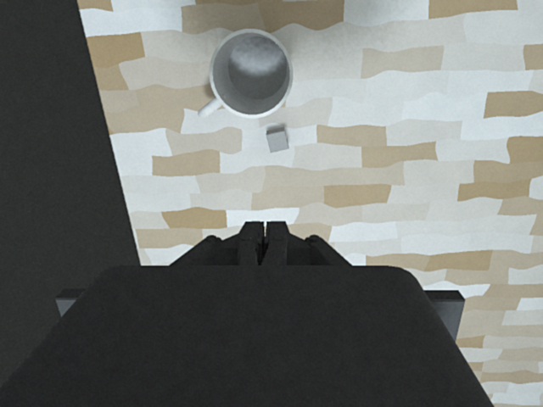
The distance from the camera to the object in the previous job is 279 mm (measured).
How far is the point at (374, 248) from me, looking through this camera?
I'd estimate 508 mm.
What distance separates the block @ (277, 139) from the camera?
About 420 mm.
